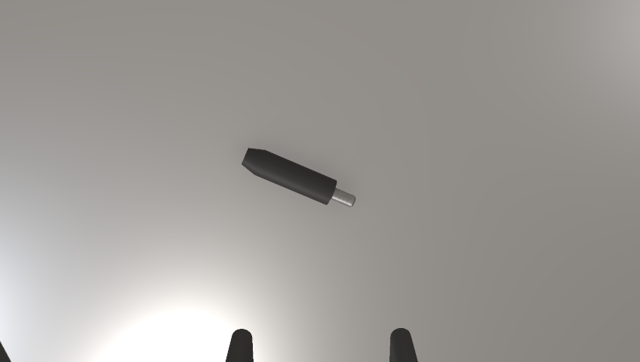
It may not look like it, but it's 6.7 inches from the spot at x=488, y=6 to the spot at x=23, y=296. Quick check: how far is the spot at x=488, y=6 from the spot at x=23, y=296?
The segment joining the spot at x=488, y=6 and the spot at x=23, y=296 has a length of 6.7 inches.
